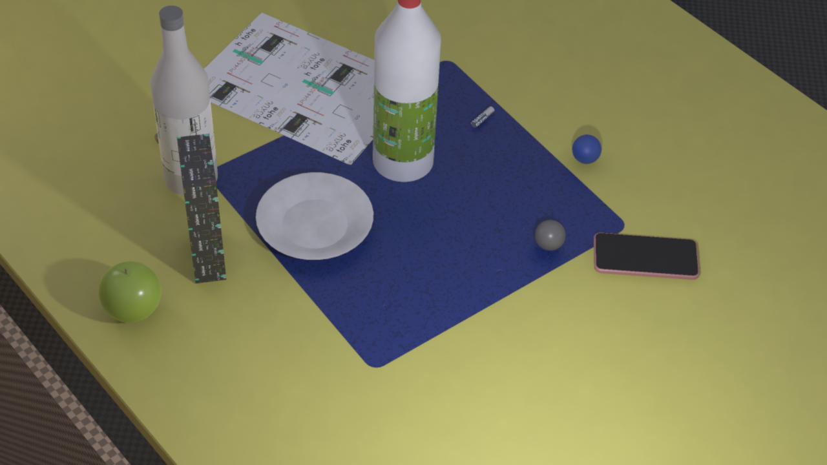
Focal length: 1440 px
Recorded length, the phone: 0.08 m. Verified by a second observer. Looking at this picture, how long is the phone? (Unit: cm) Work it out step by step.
Actual size = 8.0 cm (your figure)
There's nothing to calculate: the length is 8.0 cm.
